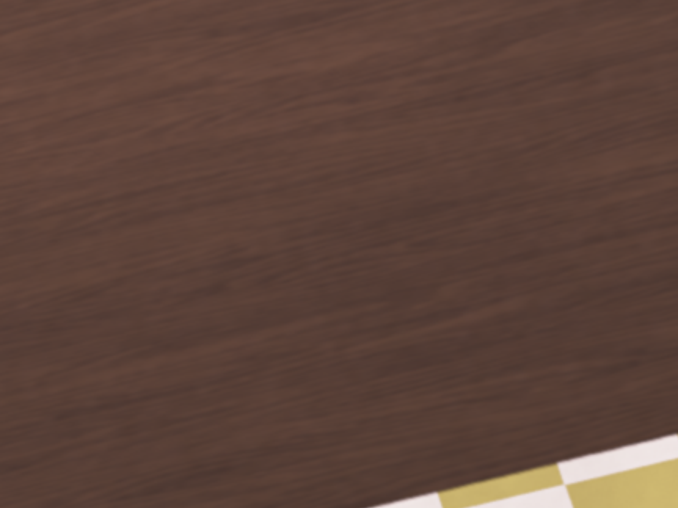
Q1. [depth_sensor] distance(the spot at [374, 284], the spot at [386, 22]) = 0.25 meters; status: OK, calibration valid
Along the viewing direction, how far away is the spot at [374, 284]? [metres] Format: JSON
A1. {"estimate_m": 1.99}

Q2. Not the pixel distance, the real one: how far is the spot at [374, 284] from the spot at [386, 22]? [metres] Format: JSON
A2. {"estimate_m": 0.25}

